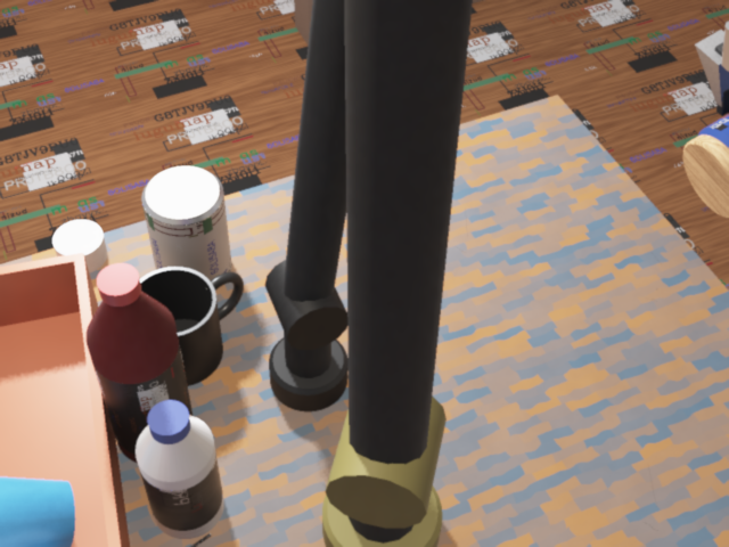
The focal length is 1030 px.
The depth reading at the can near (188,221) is 36 inches.
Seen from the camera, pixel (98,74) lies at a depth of 85.1 inches.
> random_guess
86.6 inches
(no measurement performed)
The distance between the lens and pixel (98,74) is 85.1 inches.
